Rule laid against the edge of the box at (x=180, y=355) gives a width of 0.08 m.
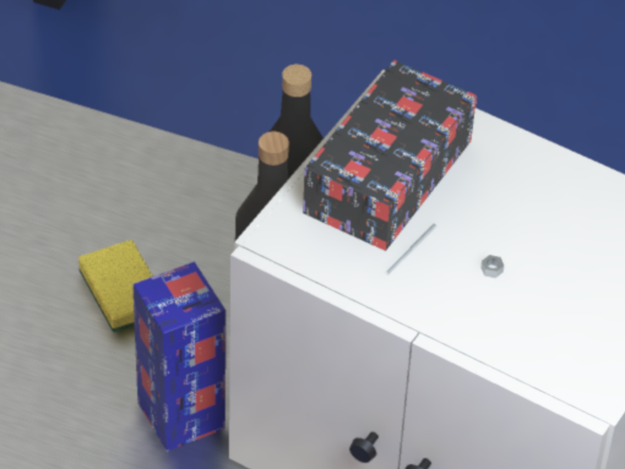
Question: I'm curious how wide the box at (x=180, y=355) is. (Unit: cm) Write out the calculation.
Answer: True span = 8.0 cm (from the question)
Answer: 8.0 cm
